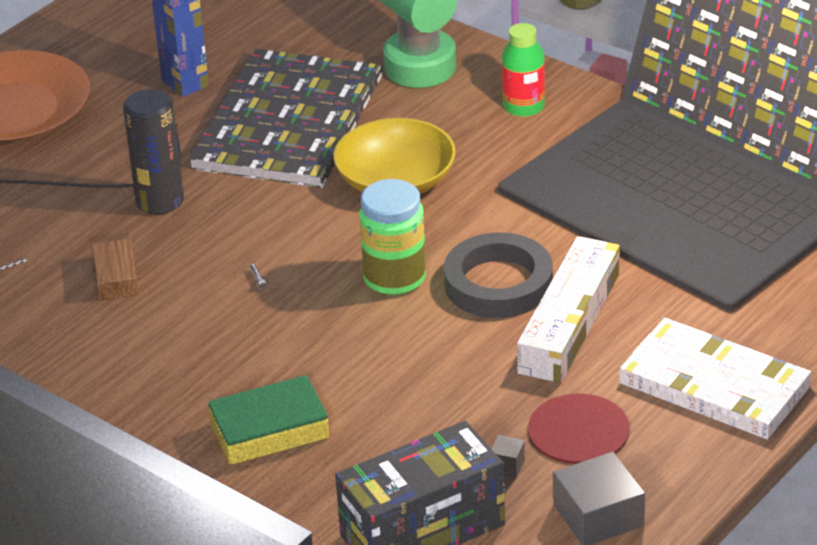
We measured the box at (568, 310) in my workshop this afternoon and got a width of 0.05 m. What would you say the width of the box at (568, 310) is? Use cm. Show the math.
Physical size ≈ 5.0 cm (given)
There's nothing to calculate: the width is 5.0 cm.
